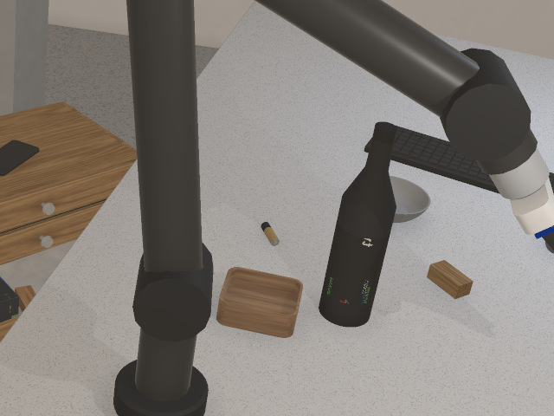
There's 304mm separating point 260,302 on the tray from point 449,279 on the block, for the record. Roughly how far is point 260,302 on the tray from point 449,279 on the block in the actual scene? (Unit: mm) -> 304mm
